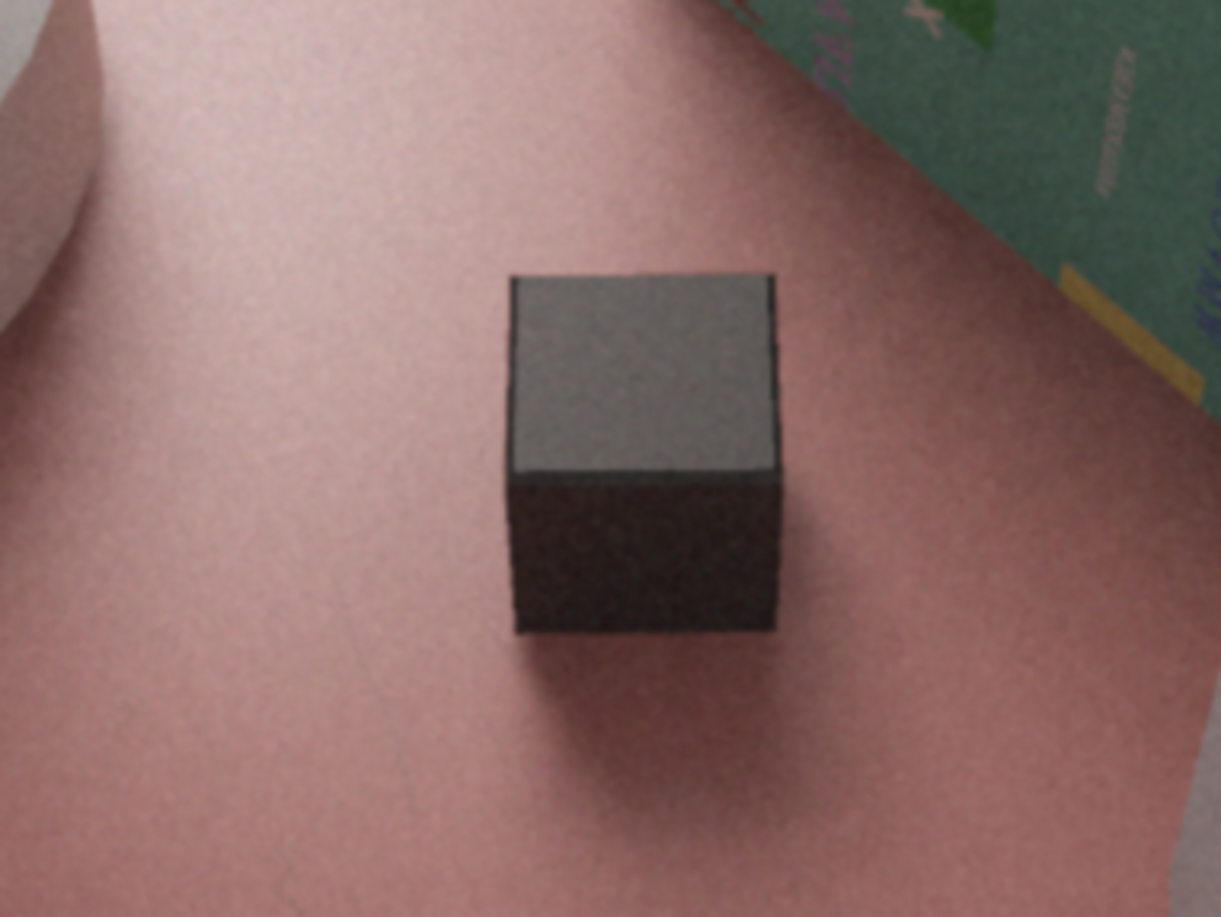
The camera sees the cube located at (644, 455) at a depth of 30.1 centimeters.
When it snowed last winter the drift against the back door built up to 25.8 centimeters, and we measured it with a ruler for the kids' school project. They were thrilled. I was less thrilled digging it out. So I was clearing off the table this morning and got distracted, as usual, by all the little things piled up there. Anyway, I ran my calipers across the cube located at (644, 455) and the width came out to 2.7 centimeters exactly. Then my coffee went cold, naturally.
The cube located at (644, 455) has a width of 2.7 centimeters.
